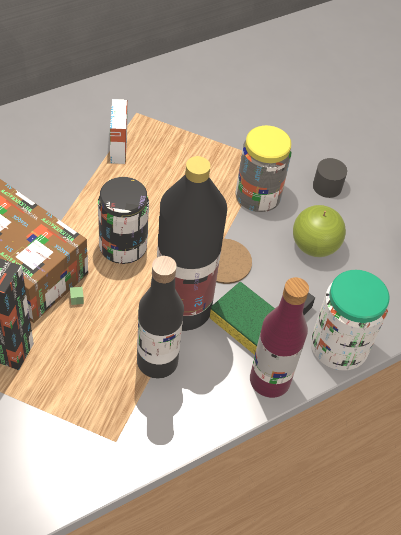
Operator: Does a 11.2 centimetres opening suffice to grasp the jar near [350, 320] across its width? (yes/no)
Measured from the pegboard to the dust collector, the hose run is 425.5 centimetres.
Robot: Yes
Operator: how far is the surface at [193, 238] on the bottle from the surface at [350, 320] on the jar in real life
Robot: Roughly 24.3 centimetres
